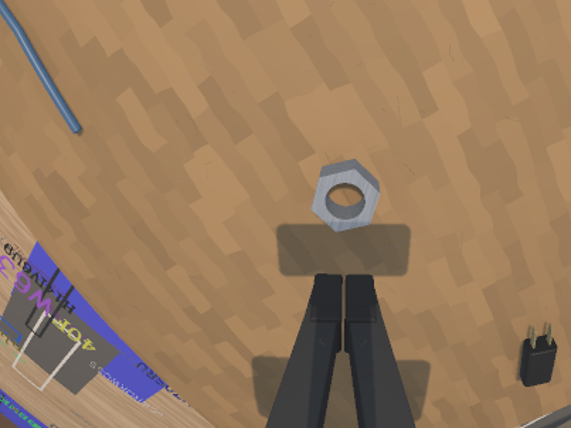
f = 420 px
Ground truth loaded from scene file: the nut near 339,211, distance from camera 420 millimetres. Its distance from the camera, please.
420 millimetres
